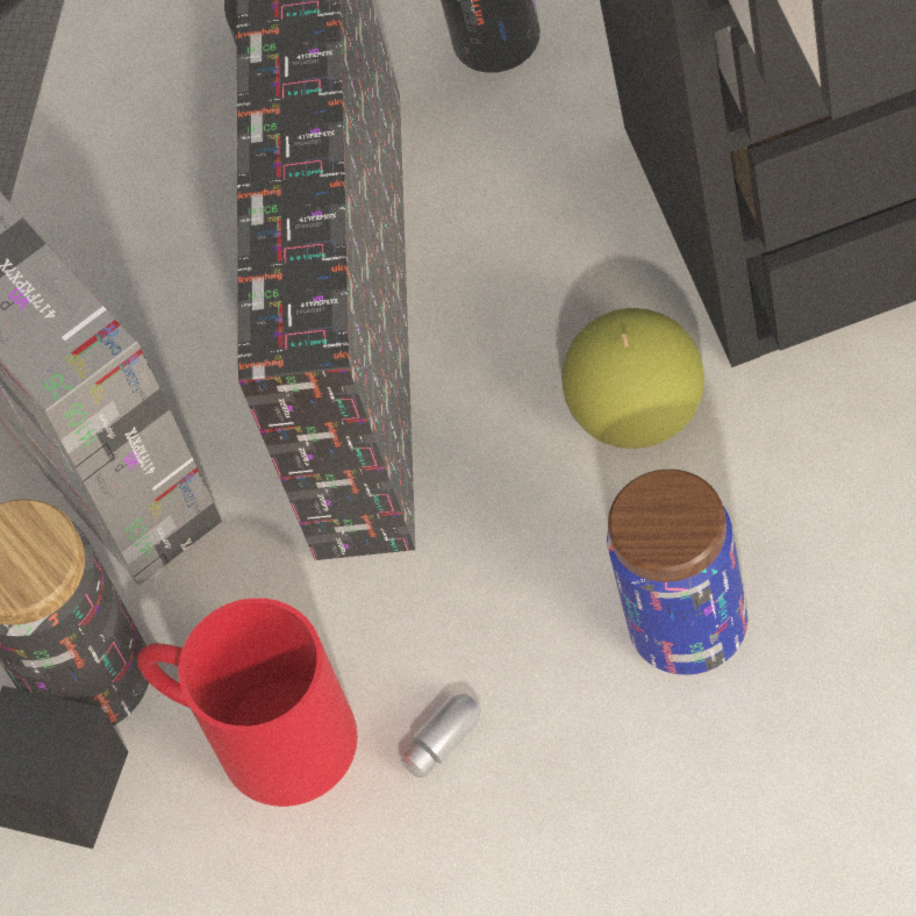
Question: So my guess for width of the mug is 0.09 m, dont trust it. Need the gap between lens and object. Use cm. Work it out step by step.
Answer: Actual size ≈ 7.4 cm
Opposite edges: (205, 735), (333, 668)
Size in pixels = sqrt((333 - 205)^2 + (735 - 668)^2) = 144 px
Focal length ≈ 3210 px
Distance from the camera = focal length * actual size / size in pixels = 3210 * 7.4 / 144 = 165.0 cm
